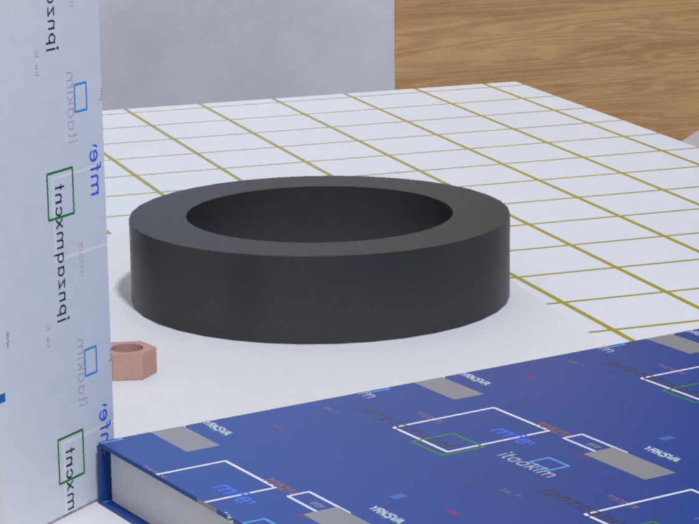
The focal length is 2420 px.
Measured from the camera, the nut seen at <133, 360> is 23.9 inches away.
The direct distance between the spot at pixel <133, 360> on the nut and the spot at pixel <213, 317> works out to 1.7 inches.
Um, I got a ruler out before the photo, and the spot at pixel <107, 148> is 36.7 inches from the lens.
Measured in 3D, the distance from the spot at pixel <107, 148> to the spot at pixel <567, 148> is 7 inches.
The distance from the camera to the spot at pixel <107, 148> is 36.7 inches.
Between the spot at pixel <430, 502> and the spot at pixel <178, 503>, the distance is 2.1 inches.
